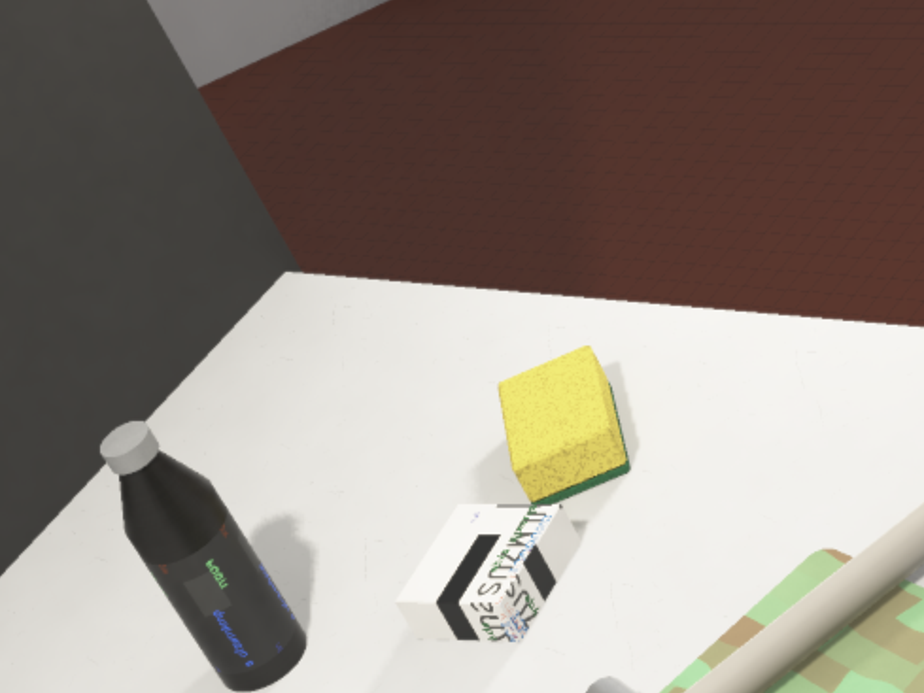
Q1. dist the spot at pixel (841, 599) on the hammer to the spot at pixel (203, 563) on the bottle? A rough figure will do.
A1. Approximately 37 cm.

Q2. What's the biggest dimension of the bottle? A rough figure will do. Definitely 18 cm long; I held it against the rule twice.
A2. 18 cm.

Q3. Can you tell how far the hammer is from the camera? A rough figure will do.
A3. Approximately 152 cm.

